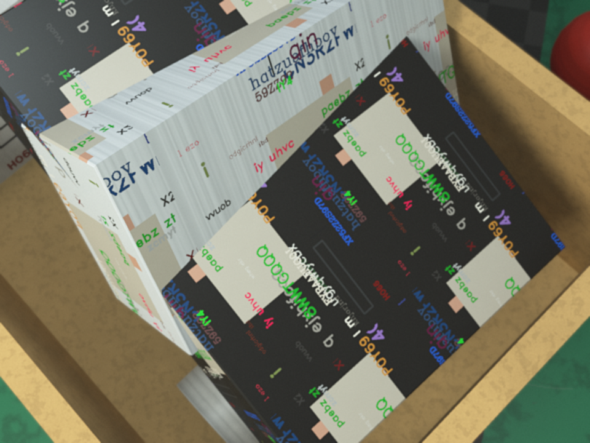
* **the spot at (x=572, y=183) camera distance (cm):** 37
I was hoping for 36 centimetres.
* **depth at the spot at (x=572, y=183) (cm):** 37
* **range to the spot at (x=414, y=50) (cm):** 33
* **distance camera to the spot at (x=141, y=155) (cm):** 26
